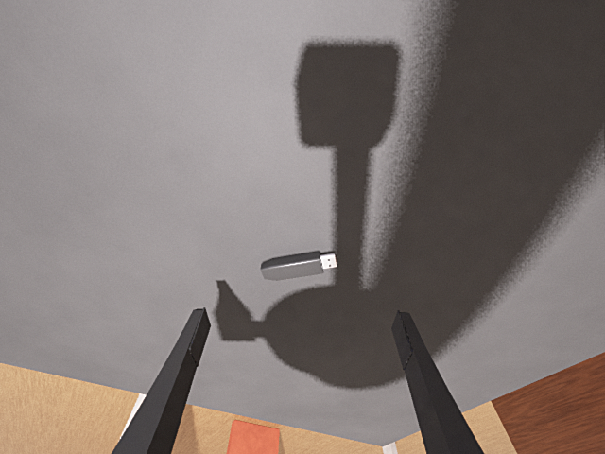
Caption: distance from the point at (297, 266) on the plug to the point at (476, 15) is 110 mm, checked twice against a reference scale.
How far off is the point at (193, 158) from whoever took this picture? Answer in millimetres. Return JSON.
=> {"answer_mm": 106}
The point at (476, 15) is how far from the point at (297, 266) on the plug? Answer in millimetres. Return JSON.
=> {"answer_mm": 110}
